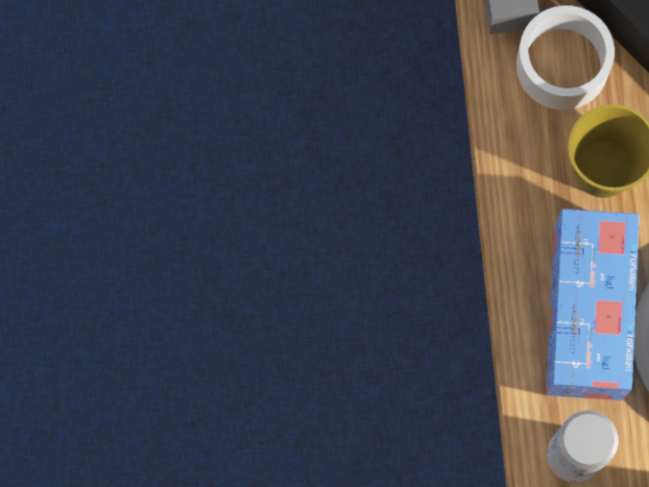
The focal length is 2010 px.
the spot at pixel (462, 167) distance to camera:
2.77 meters
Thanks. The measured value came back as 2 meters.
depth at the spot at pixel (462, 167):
2 meters
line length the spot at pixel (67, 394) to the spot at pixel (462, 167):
0.45 meters
